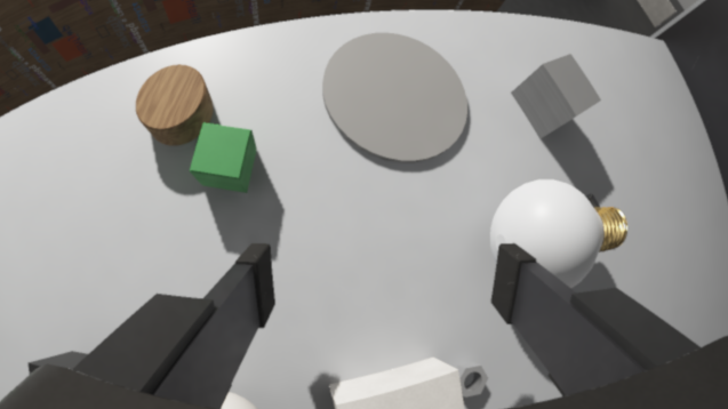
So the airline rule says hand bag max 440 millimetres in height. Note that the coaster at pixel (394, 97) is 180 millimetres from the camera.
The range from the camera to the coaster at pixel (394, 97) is 180 millimetres.
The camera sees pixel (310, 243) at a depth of 158 millimetres.
